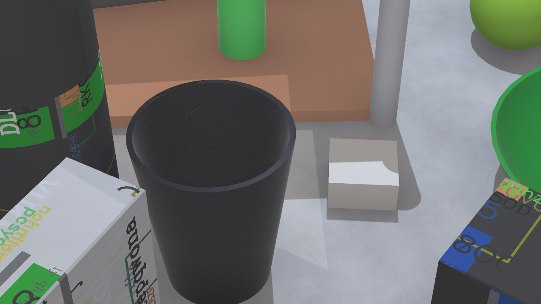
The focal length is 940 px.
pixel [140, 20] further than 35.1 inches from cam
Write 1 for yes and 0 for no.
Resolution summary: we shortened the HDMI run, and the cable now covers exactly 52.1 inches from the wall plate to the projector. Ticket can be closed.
0
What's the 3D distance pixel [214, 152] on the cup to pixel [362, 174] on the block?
3.7 inches
